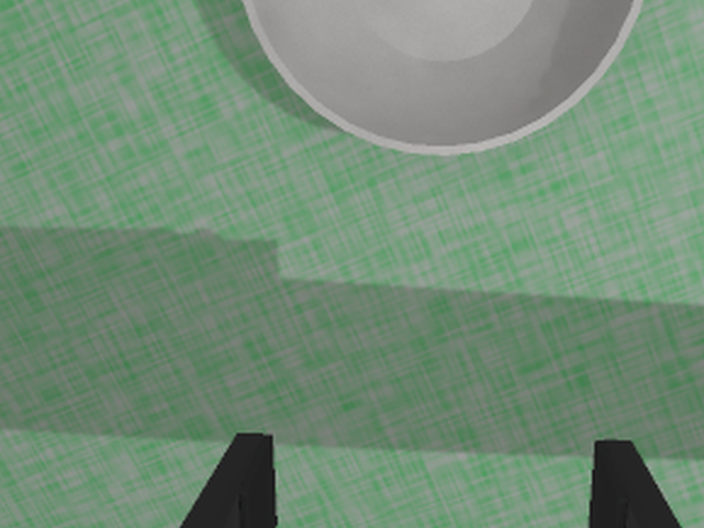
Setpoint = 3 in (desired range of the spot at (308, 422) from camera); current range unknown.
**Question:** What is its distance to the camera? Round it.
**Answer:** 13 in

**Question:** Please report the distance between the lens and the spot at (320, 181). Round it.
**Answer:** 12 in

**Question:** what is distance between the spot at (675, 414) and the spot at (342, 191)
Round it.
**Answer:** 7 in

